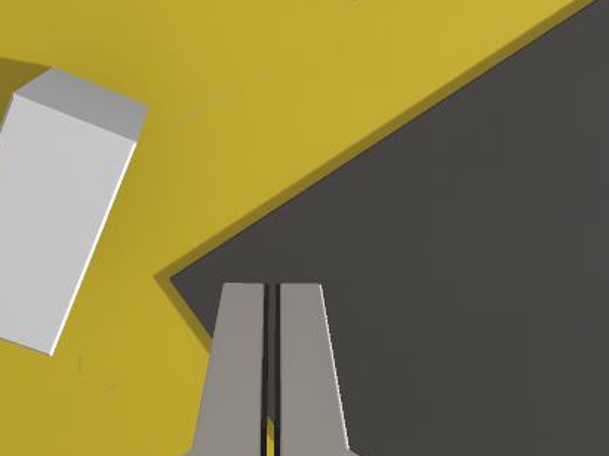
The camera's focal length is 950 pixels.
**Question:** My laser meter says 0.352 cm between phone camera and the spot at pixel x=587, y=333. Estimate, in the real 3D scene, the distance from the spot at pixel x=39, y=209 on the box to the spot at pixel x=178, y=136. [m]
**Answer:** approx. 0.083 m

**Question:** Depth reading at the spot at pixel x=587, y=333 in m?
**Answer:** It looks closer to 0.352 m, so I'd double-check that 0.352 cm.

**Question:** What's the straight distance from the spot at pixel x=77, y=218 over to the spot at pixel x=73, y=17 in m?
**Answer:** approx. 0.09 m

